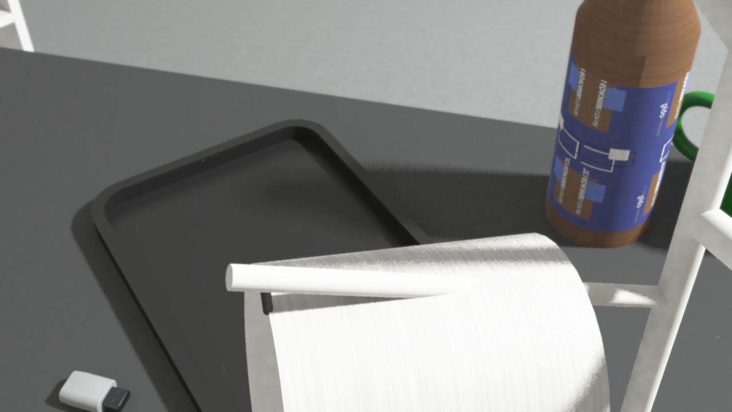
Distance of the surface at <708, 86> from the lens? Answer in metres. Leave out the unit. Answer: 2.26
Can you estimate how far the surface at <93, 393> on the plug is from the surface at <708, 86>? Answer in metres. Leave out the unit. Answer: 2.05
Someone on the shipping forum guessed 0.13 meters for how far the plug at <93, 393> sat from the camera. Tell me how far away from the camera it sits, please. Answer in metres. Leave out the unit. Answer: 0.5
